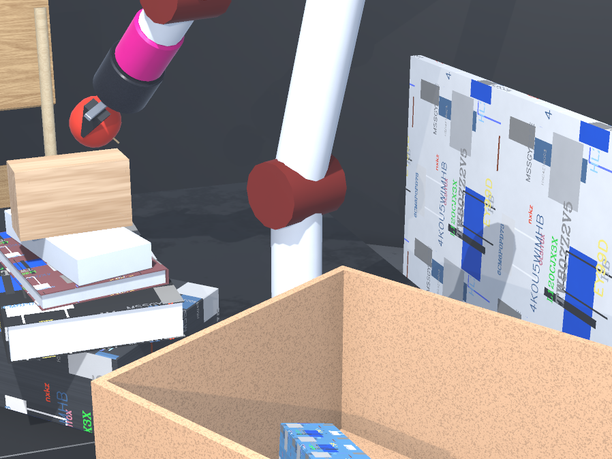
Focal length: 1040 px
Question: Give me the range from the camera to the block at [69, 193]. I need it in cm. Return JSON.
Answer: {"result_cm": 92.9}

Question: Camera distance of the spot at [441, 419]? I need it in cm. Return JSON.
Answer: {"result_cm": 93.8}

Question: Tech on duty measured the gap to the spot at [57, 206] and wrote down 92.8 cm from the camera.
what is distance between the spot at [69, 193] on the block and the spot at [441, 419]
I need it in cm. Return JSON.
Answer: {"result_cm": 39}

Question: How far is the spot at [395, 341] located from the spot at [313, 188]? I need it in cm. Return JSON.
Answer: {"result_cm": 20.9}

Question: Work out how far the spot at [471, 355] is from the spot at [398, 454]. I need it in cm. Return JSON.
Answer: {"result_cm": 14.3}

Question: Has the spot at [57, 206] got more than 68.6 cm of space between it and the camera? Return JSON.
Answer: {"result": true}

